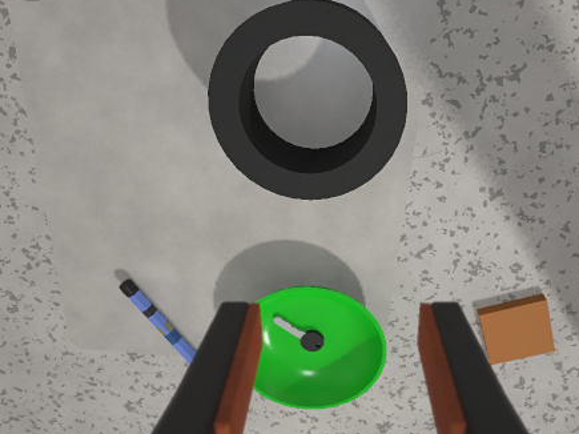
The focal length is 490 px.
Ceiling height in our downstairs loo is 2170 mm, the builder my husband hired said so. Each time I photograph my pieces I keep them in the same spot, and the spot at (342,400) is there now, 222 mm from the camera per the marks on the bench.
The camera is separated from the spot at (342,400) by 222 mm.
